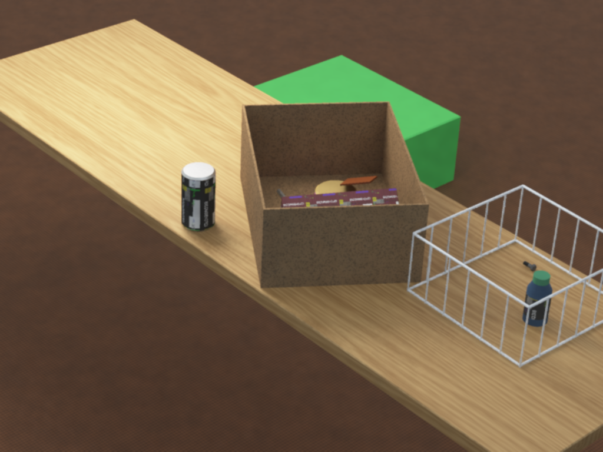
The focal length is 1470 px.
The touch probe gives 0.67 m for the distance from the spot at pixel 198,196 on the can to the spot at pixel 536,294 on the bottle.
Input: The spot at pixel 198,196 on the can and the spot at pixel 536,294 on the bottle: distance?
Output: 0.67 m.
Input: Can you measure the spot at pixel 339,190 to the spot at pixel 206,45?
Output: 2.61 m.
